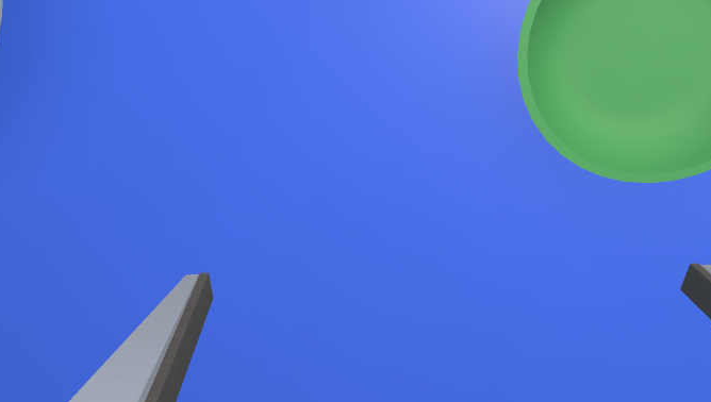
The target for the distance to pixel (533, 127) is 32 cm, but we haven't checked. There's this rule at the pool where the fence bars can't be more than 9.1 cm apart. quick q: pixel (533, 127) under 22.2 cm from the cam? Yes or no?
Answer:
Yes
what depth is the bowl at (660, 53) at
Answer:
16 cm
